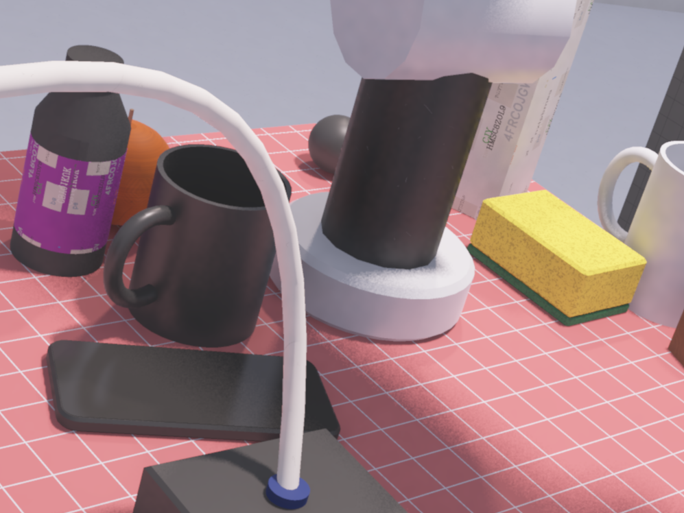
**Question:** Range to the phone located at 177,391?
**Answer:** Somewhere near 783 mm.

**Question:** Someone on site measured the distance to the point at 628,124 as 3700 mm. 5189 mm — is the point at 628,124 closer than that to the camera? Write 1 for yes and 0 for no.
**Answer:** 1

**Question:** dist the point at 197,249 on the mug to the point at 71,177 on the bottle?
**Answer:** Straight line: 77 mm.

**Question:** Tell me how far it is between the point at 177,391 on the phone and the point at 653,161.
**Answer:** 361 mm

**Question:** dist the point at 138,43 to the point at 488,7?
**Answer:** I get 2661 mm.

